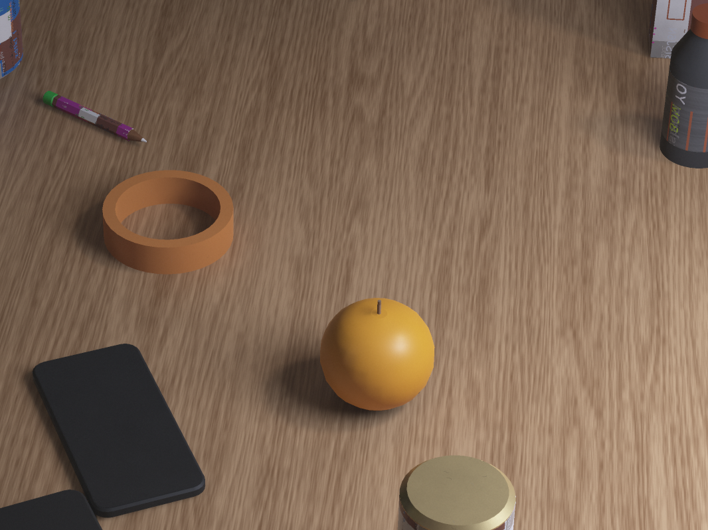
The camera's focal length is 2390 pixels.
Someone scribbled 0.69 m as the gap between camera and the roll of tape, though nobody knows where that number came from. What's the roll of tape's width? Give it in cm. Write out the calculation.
Depth: about 171.5 cm
Edge pixels: (103, 225), (233, 219)
Apparent size = sqrt((233 - 103)^2 + (225 - 219)^2) = 130 px
True size = depth * apparent size / focal length = 171.5 * 130 / 2390 = 9.3 cm
